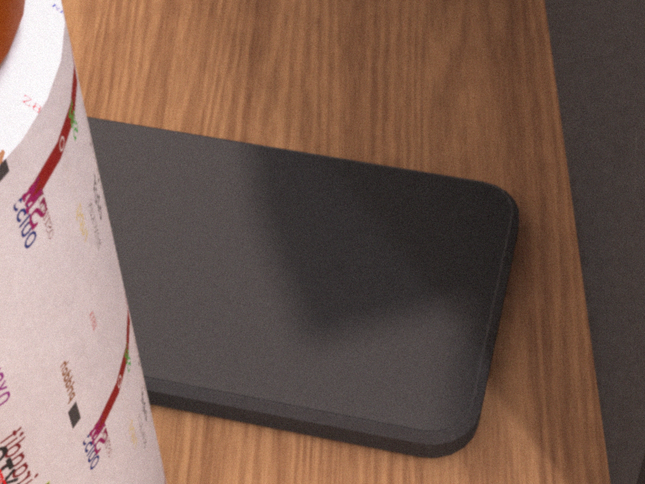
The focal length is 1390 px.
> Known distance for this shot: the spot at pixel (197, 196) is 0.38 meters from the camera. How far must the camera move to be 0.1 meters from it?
It works out to 0.28 meters.
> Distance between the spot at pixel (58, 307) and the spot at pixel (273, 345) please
A straight line from the spot at pixel (58, 307) to the spot at pixel (273, 345) would be 0.135 meters long.
